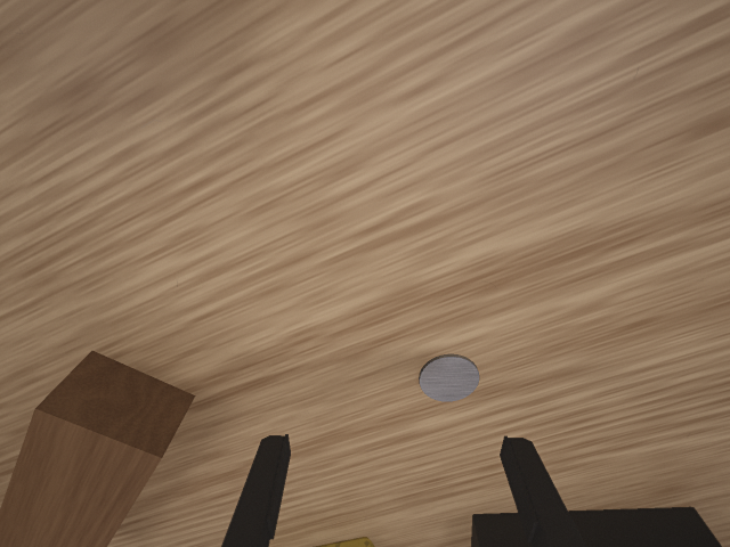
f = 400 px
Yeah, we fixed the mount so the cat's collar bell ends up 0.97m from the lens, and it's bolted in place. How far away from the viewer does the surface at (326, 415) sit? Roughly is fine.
Depth: 0.17m.
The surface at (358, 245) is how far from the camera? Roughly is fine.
0.13m.
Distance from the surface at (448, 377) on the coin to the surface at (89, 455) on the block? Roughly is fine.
~0.13m
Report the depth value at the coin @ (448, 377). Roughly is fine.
Looks like 0.16m.
